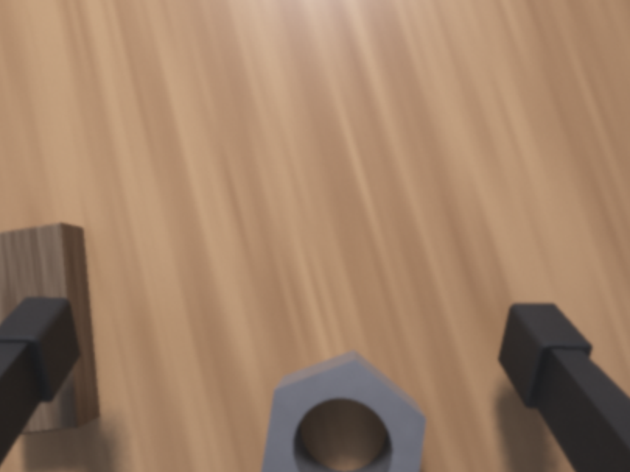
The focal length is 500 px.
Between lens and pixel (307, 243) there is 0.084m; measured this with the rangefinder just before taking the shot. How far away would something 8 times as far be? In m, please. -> 0.672
